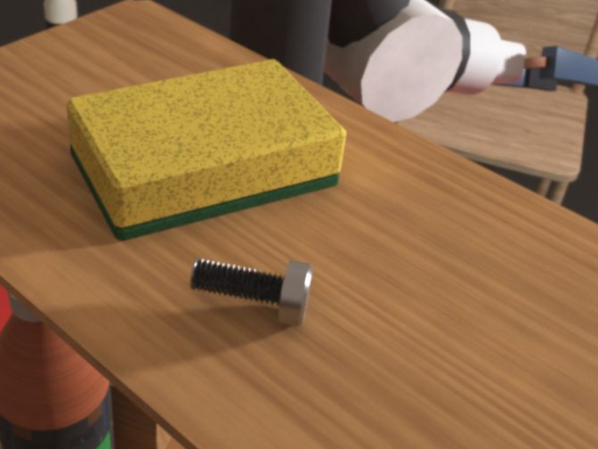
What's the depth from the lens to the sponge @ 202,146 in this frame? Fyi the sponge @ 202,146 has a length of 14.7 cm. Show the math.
Physical span ≈ 14.7 cm (as stated)
Edge pixels: (81, 173), (324, 110)
Span in pixels = √((324 − 81)² + (173 − 110)²) = 251 px
Focal length ≈ 840 px
Depth = focal length × physical span / span in pixels = 840 × 14.7 / 251 = 49.2 cm
